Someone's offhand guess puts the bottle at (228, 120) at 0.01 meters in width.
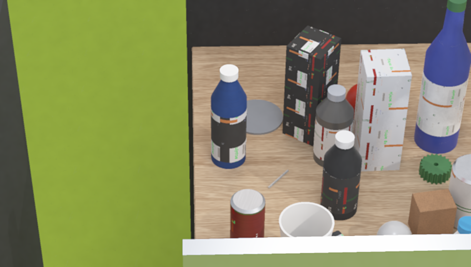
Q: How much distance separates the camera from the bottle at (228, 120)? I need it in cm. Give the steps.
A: Real span ≈ 5.8 cm
Edges: (211, 116), (246, 116)
Span in pixels = 246 - 211 = 35 px
Focal length ≈ 1230 px
Distance from the camera = focal length · real span / span in pixels = 1230 · 5.8 / 35 = 203.8 cm
